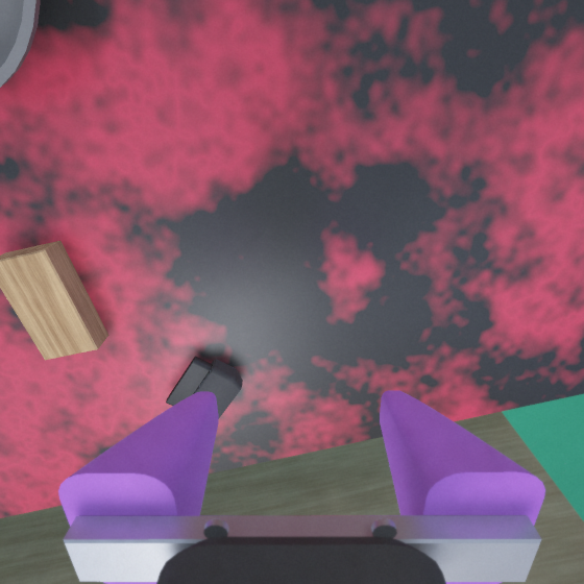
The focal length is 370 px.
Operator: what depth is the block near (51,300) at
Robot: About 152 mm.
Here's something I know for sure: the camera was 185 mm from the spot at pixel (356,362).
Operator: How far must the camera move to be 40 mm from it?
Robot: 145 mm.
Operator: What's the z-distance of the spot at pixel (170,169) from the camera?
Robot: About 143 mm.
